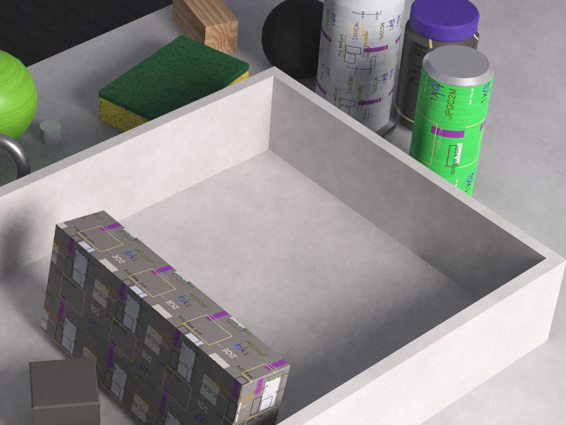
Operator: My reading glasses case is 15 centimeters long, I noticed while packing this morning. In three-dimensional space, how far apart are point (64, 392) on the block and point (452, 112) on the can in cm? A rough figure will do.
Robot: 36
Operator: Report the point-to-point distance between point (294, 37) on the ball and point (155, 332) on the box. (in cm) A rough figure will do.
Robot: 41
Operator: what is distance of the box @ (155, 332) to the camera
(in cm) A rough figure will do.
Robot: 92
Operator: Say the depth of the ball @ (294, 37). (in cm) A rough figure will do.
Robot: 126
